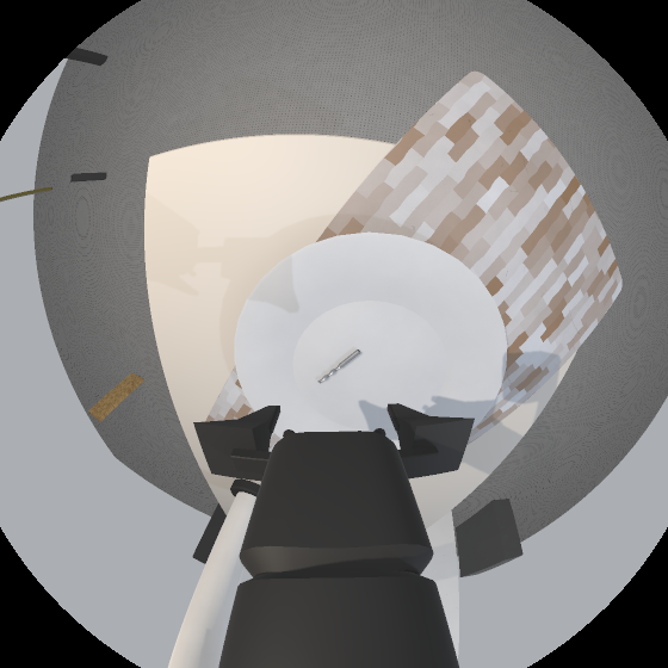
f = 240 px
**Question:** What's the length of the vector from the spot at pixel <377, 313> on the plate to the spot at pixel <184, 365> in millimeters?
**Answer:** 240

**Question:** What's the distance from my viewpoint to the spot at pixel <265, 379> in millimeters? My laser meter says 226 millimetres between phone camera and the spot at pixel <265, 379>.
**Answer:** 226

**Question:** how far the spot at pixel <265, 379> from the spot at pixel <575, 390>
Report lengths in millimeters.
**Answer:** 1902

